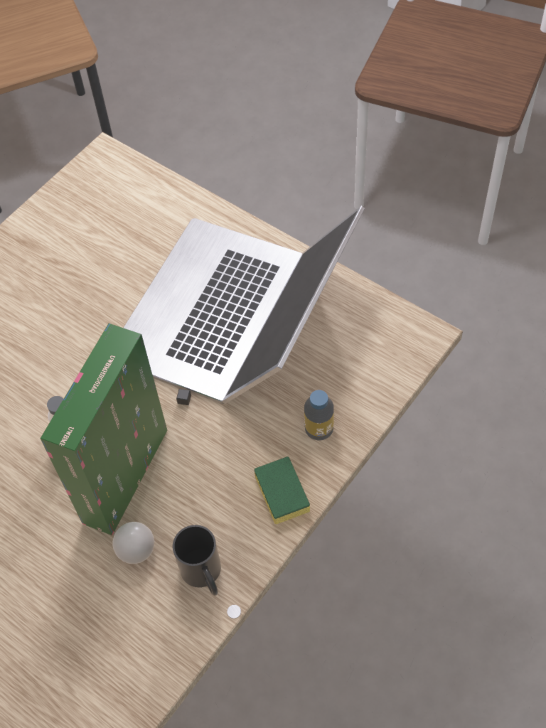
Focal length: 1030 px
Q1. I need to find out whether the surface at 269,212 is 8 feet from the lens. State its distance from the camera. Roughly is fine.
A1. 10 feet

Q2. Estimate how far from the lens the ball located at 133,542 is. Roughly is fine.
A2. 5 feet

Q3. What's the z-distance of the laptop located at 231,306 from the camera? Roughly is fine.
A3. 6 feet

